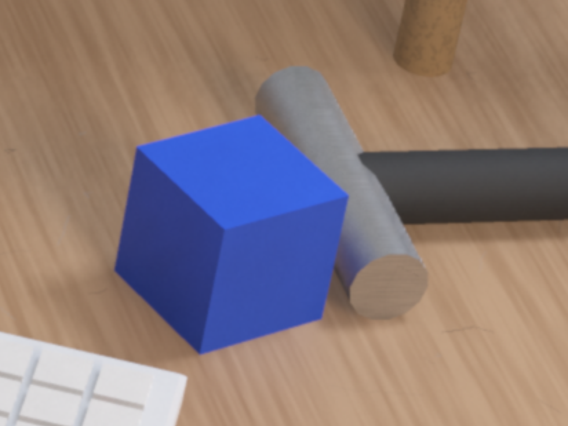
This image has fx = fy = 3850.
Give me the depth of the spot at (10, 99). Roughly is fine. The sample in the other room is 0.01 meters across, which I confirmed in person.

1.32 meters

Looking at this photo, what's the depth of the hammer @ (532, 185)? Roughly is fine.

1.3 meters

